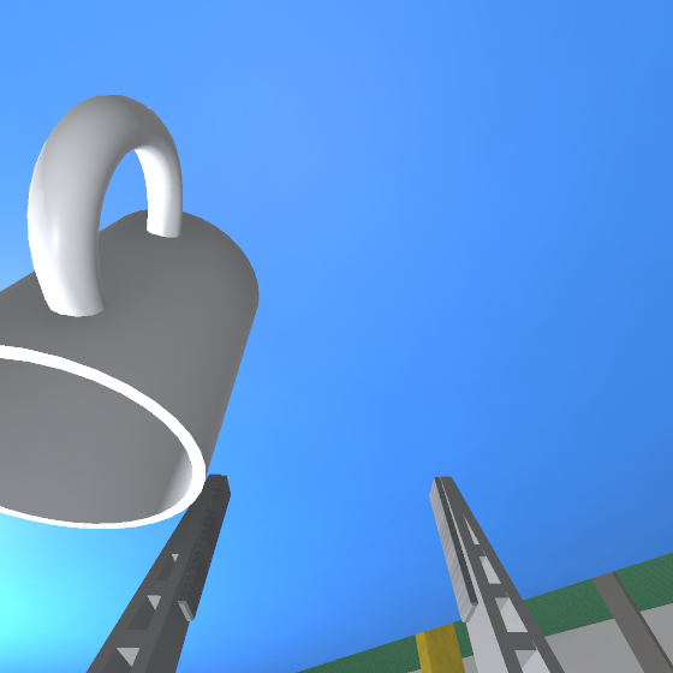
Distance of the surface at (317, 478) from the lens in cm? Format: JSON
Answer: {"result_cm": 22.9}
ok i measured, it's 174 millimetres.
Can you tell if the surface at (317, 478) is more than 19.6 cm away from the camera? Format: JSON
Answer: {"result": false}
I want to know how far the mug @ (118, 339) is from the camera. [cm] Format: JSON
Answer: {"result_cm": 5.1}
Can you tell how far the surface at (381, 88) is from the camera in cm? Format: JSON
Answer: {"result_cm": 8}
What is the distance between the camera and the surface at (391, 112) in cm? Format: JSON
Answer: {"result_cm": 8.2}
